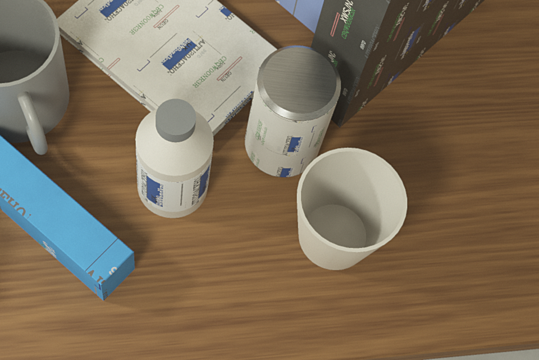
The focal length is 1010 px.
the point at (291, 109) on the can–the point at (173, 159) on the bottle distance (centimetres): 9.7
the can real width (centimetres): 6.3
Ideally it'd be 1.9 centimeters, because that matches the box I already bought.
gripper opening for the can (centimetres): 6.3
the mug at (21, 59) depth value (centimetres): 89.4
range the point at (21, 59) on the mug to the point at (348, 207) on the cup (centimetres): 31.8
